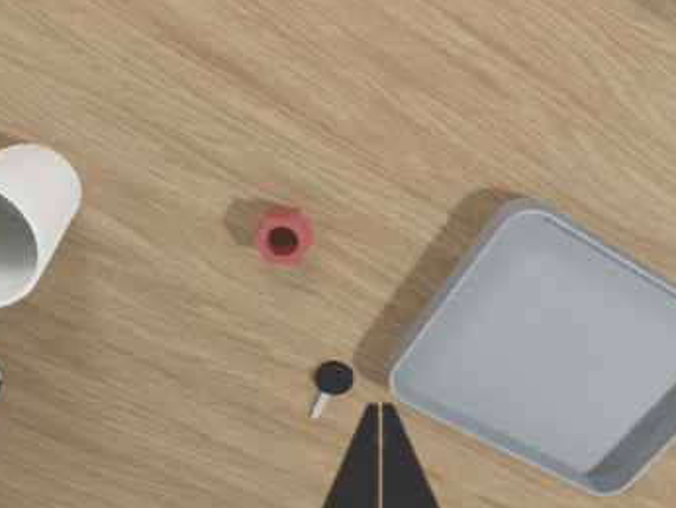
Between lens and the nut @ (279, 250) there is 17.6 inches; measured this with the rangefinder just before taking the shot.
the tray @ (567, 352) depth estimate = 19.2 inches.
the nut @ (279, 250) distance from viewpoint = 17.6 inches.
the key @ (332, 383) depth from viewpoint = 19.9 inches.
